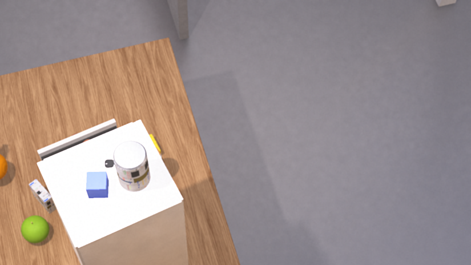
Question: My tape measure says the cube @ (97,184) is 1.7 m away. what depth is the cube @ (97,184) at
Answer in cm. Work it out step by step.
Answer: Depth = 170.0 cm, as given
There's nothing to calculate: the depth is 170.0 cm.
